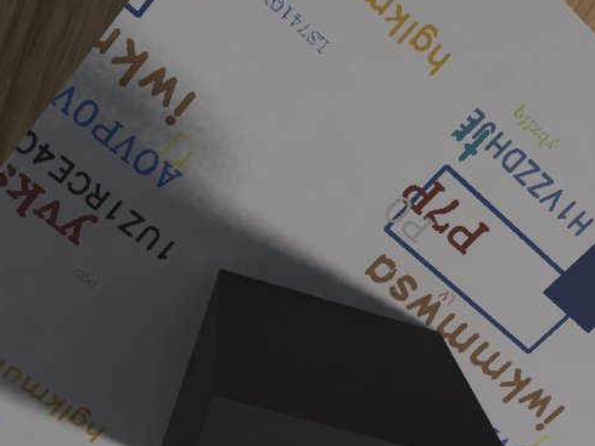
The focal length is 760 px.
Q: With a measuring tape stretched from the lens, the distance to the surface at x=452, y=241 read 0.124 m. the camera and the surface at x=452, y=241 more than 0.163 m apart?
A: Nope.
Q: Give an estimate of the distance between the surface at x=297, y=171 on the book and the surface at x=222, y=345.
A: Roughly 0.033 m.
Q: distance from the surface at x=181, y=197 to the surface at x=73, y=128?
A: Roughly 0.019 m.
